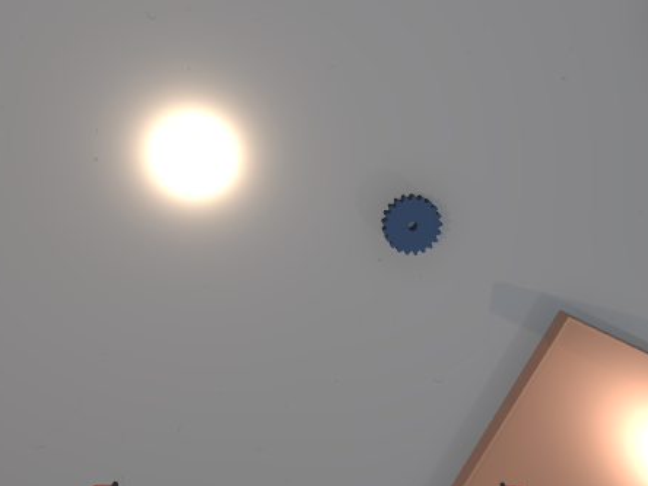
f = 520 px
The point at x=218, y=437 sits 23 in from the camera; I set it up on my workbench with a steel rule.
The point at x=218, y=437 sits 23 in from the camera.
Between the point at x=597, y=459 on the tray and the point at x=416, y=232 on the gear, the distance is 14 in.
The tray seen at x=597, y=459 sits 23 in from the camera.
